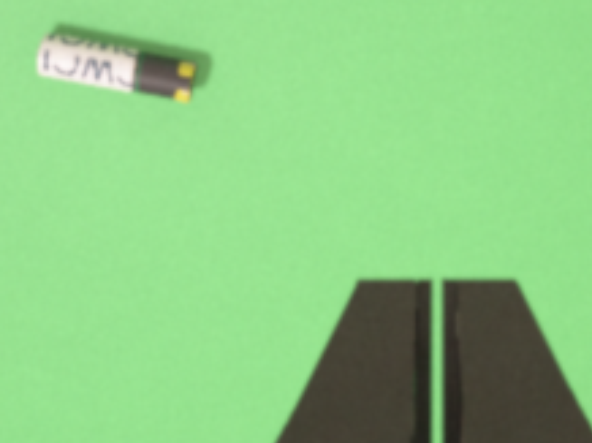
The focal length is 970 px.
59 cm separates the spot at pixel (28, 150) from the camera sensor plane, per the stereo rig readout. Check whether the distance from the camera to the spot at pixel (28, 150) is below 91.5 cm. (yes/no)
yes
